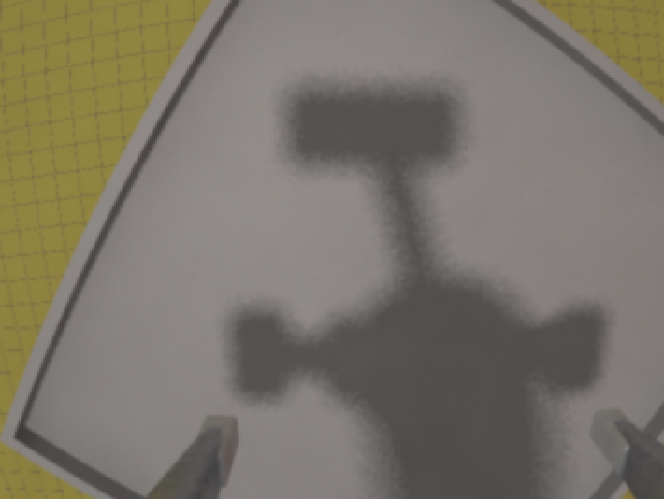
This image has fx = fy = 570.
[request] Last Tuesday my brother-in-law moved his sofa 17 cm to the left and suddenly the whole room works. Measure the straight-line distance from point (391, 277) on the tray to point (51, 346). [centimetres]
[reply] 14.9
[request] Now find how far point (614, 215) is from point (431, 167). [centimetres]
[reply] 8.5
